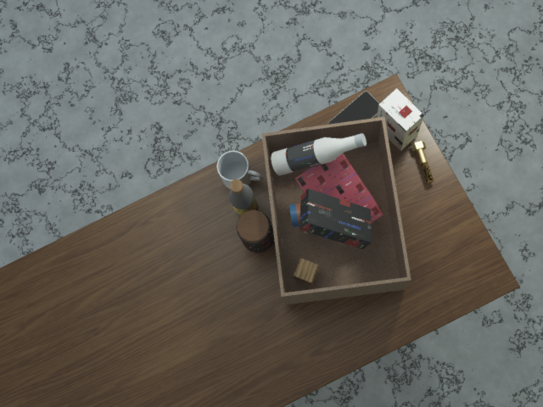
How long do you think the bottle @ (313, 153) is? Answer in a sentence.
The overall length of the bottle @ (313, 153) works out to 0.24 meters.
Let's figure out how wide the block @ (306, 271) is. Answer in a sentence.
The block @ (306, 271) has a width of 0.05 meters.
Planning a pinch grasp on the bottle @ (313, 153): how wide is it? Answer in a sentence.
The bottle @ (313, 153) measures 0.06 meters across.
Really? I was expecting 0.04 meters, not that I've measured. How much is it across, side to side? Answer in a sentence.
Width-wise, the bottle @ (313, 153) comes in at 0.06 meters.
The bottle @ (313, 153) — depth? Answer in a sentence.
The distance from the camera to the bottle @ (313, 153) is 1.85 meters.
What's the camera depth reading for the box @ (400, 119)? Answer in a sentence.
The box @ (400, 119) sits 1.89 meters from the camera.
